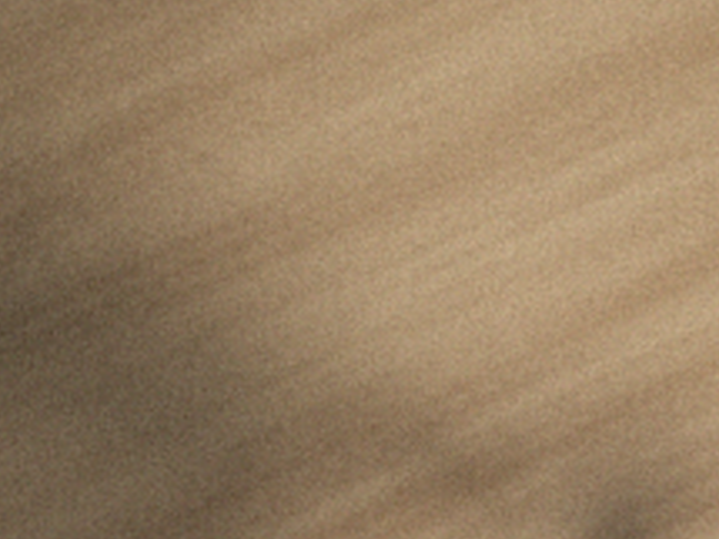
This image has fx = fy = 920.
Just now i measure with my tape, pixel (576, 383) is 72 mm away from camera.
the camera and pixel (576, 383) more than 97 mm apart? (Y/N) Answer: N
